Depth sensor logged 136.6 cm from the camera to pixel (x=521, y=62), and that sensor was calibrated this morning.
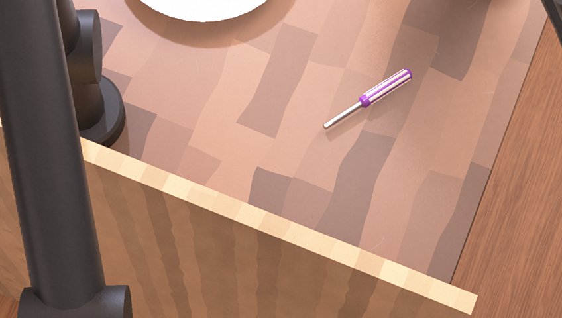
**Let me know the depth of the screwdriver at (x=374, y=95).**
133 cm from the camera.

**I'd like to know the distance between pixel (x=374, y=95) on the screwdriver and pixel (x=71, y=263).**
Straight line: 55.3 cm.

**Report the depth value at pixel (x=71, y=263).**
87.9 cm.

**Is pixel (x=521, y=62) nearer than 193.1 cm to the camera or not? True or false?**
true

